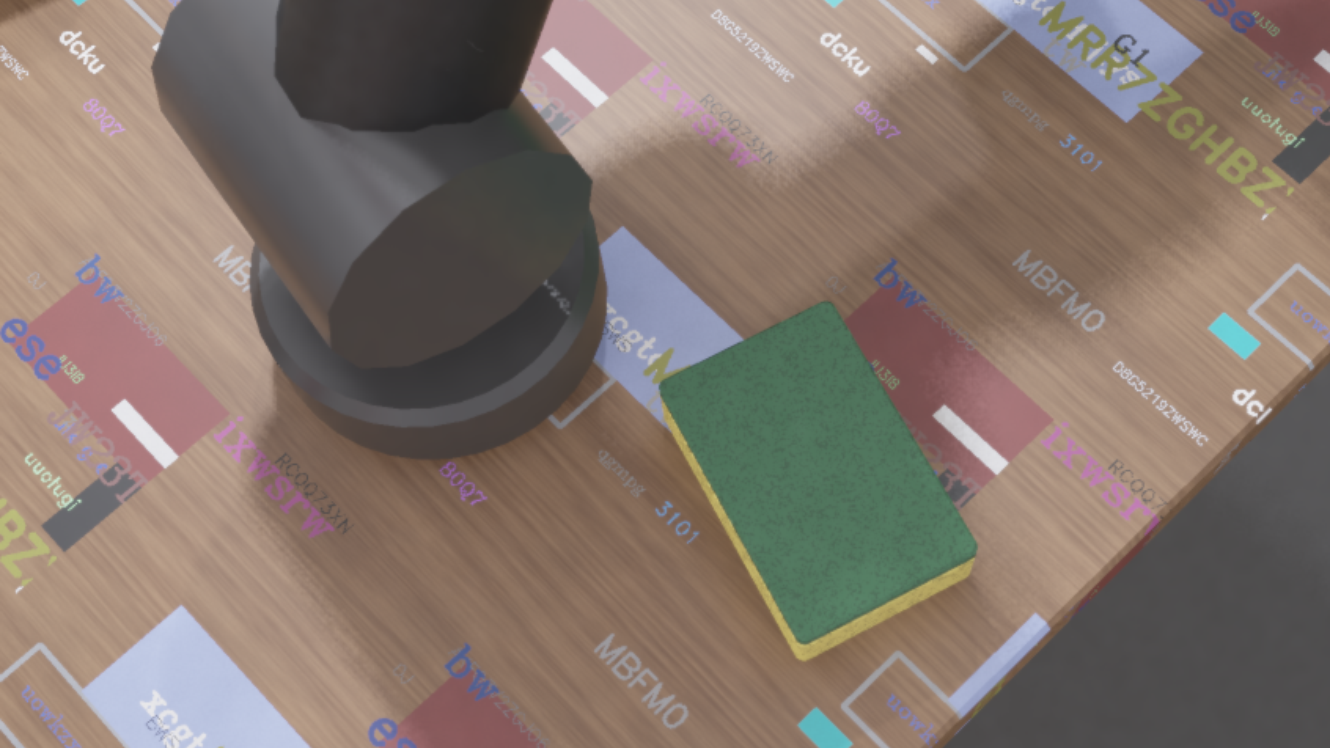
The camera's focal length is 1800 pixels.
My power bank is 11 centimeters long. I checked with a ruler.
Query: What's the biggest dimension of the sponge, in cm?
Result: 9.3
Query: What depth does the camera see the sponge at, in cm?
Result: 52.1
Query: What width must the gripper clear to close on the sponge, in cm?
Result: 6.1
